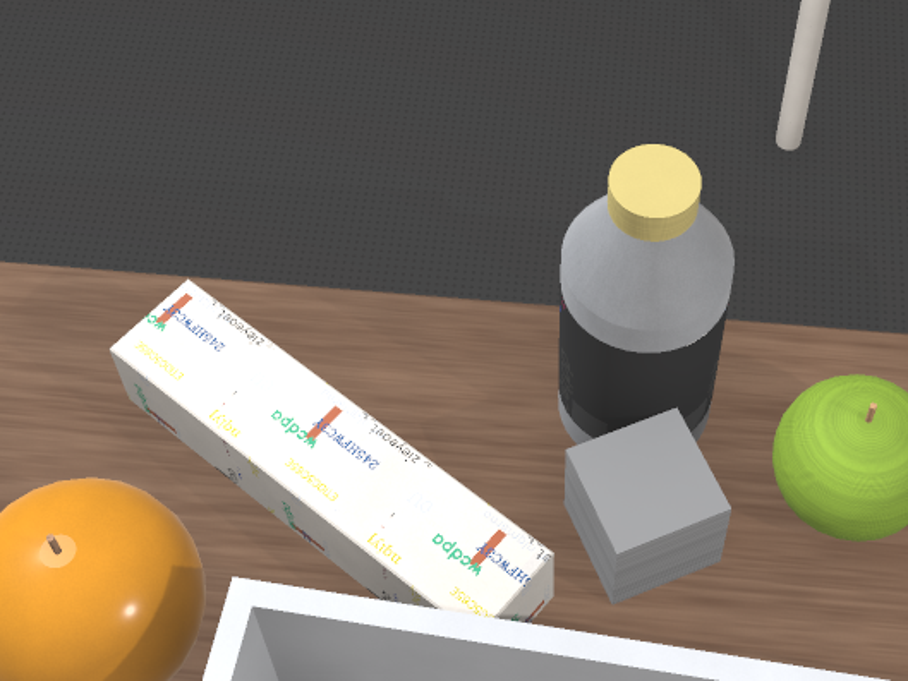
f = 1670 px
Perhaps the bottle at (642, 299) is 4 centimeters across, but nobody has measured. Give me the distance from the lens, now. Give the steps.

True size ≈ 5.8 cm
Opposite edges: (560, 292), (728, 296)
Size in pixels = √((728 − 560)² + (296 − 292)²) = 168 px
Depth = focal length × true size / size in pixels = 1670 × 5.8 / 168 = 57.7 cm
